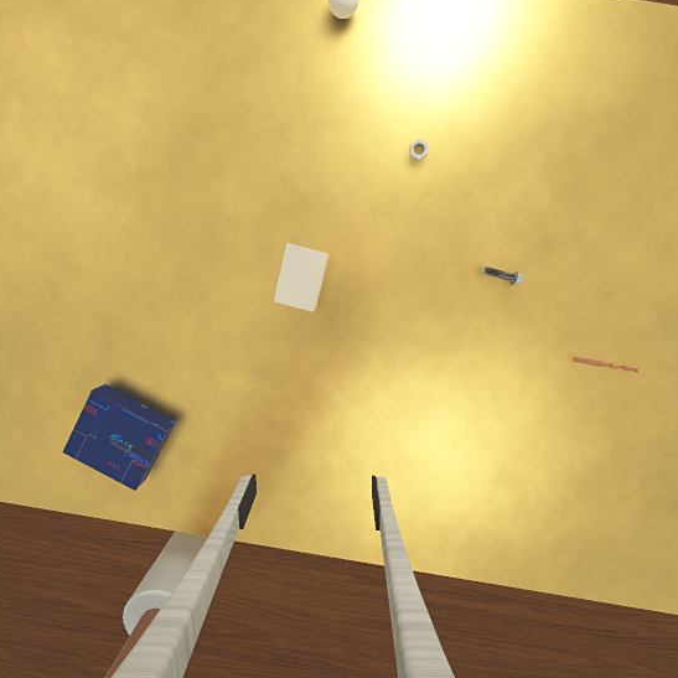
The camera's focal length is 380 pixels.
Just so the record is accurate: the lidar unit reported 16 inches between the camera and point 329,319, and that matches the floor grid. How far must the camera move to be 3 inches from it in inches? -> 13
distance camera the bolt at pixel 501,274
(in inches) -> 15
